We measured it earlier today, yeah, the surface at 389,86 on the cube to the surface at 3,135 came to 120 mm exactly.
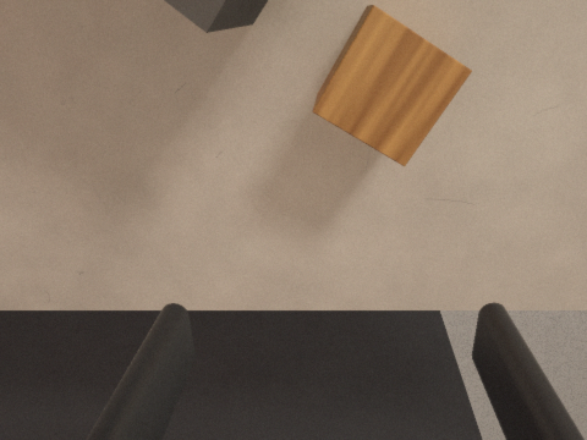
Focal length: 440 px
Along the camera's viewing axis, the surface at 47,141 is 141 mm out.
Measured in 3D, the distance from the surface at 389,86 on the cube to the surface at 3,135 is 120 mm.
